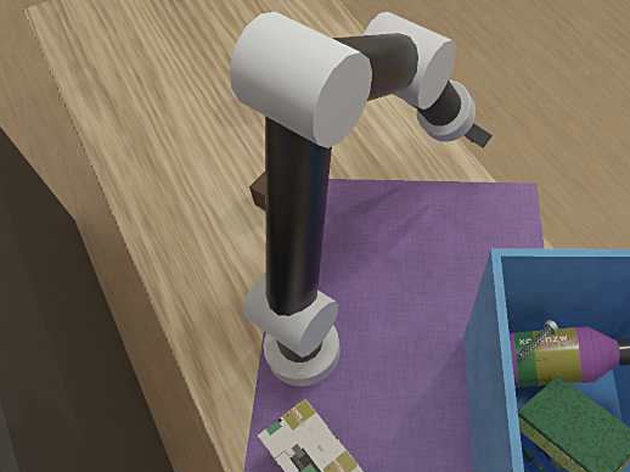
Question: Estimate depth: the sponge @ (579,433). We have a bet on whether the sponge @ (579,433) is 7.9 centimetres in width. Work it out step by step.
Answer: Real span ≈ 7.0 cm
Edges: (556, 459), (599, 406)
Span in pixels = √((599 - 556)² + (459 - 406)²) = 68 px
Focal length ≈ 580 px
Distance from the camera = focal length · real span / span in pixels = 580 · 7.0 / 68 = 59.7 cm
